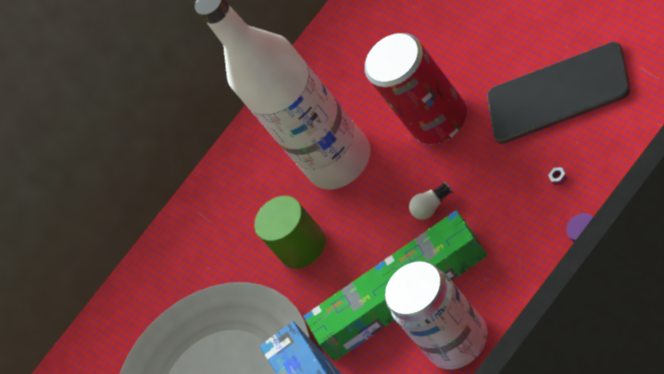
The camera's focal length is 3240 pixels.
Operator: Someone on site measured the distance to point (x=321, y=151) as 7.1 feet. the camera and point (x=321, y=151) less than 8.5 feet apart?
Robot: Yes.
